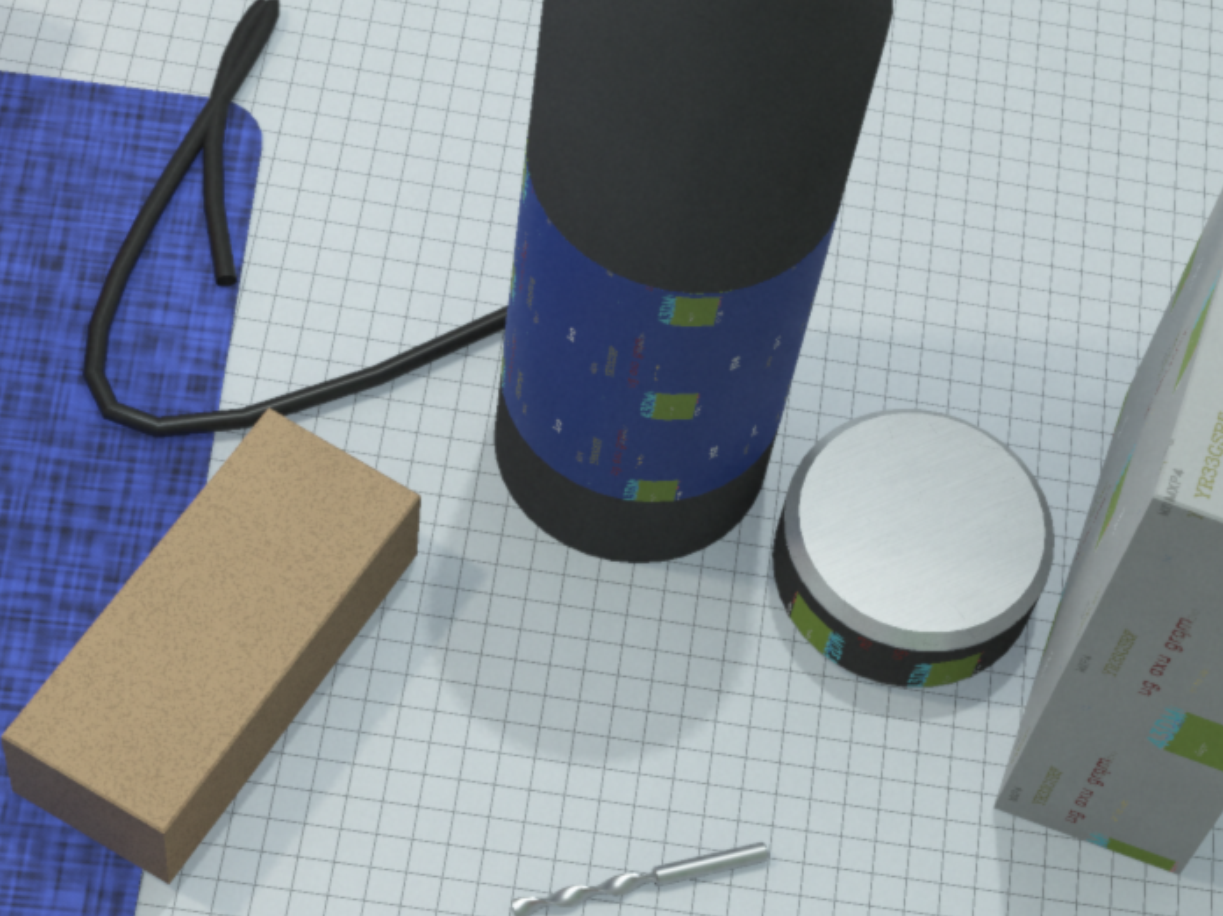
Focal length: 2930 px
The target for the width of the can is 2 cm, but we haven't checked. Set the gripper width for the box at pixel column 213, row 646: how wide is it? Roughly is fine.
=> About 6 cm.
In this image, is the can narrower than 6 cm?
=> No.
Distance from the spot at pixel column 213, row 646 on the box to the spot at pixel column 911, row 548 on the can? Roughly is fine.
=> About 21 cm.
